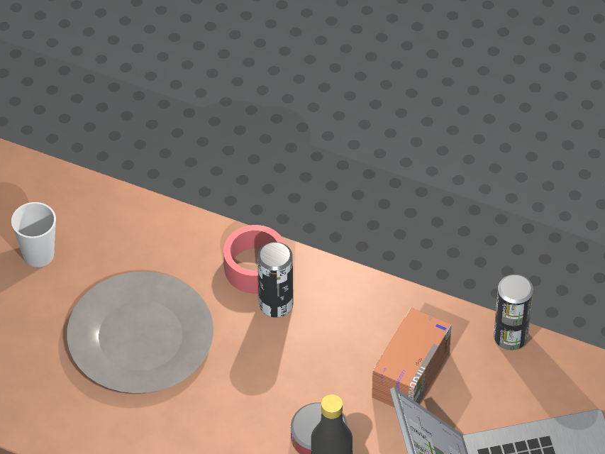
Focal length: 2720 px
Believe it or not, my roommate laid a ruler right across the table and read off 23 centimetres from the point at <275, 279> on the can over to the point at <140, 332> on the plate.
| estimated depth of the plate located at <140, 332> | 410 centimetres |
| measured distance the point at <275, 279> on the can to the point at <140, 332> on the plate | 23 centimetres |
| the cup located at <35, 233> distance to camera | 419 centimetres |
